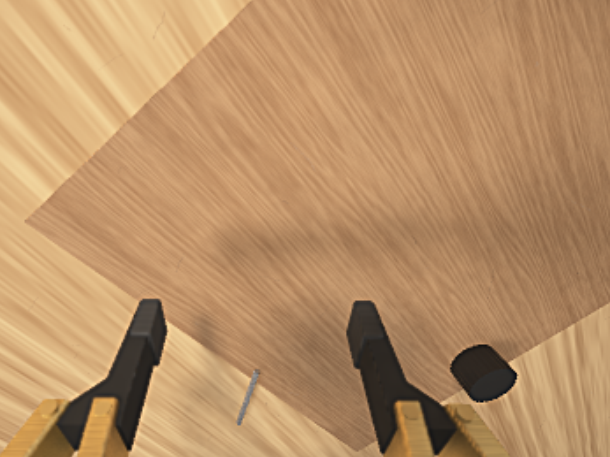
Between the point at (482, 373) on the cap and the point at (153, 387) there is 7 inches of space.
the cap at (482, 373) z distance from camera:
8.3 inches
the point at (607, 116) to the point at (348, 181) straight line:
4.4 inches
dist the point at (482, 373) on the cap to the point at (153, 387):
7 inches
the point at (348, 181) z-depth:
5.8 inches
